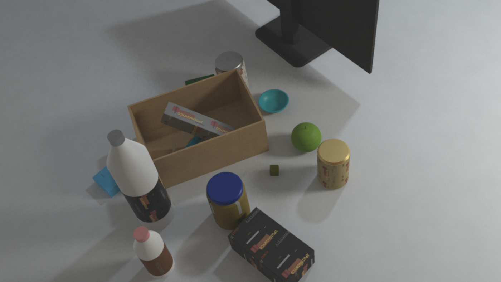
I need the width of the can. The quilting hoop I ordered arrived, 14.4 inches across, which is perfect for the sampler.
2.8 inches
